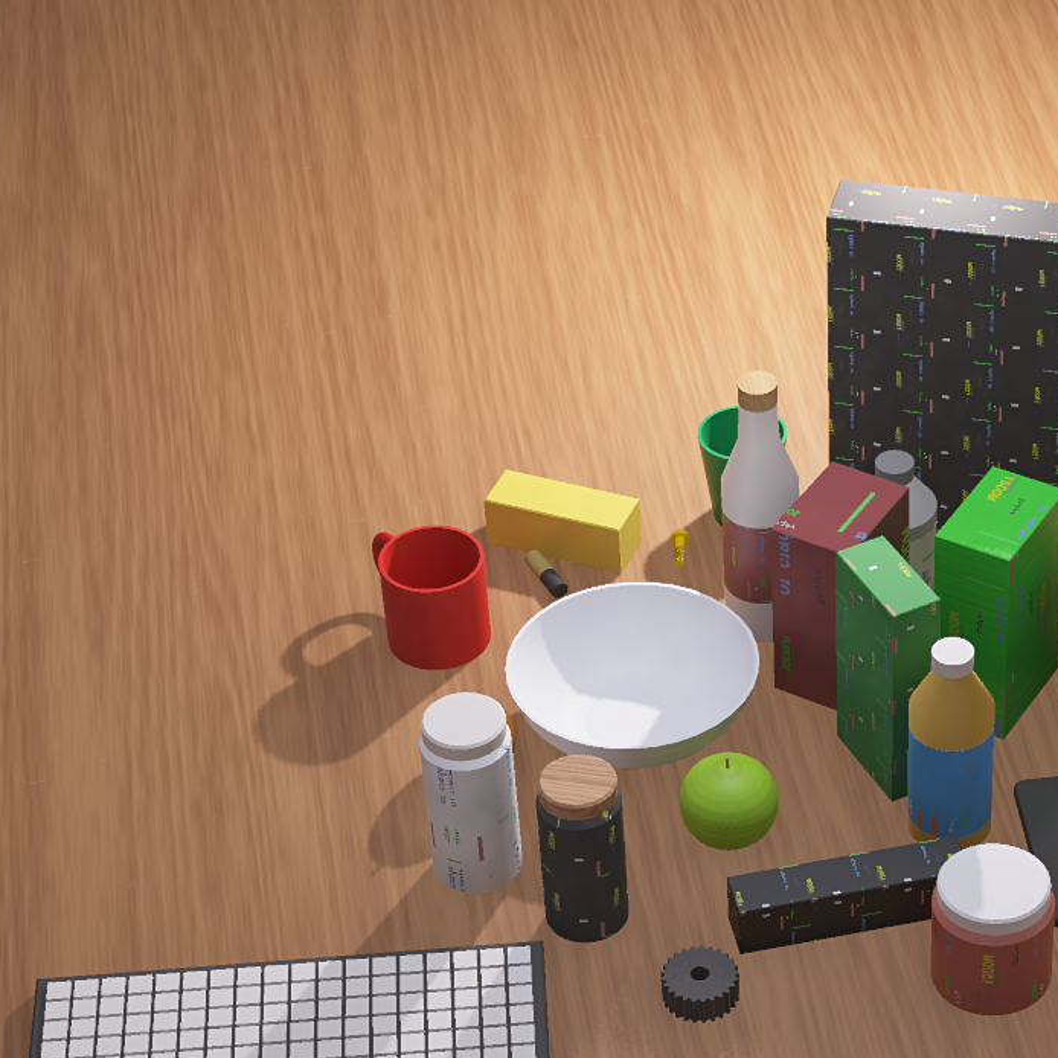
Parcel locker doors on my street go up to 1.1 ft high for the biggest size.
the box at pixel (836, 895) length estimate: 0.5 ft.
